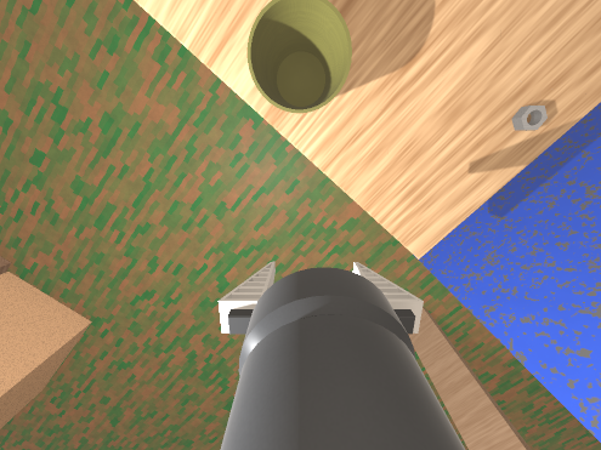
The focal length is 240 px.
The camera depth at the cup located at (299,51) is 261 millimeters.
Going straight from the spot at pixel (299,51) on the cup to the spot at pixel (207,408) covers 2148 millimeters.
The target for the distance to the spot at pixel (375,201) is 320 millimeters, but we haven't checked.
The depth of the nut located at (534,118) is 276 millimeters.
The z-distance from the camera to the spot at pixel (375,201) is 317 millimeters.
